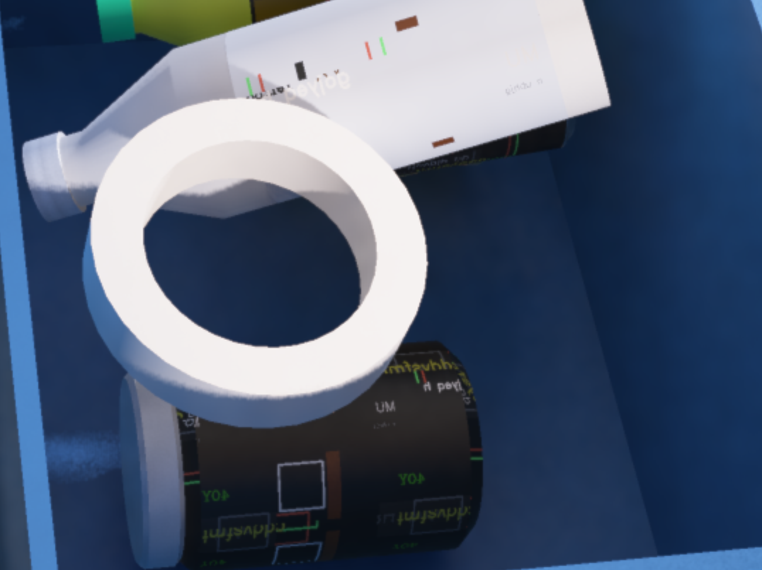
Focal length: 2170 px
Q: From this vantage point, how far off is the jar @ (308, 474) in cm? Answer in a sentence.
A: The distance from the camera to the jar @ (308, 474) is 76.5cm.
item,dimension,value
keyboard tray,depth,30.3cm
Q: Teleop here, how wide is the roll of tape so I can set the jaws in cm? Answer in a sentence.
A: The width of the roll of tape is 10.7cm.
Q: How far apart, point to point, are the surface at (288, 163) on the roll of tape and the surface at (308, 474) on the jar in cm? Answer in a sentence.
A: The direct distance between the surface at (288, 163) on the roll of tape and the surface at (308, 474) on the jar works out to 11.8cm.
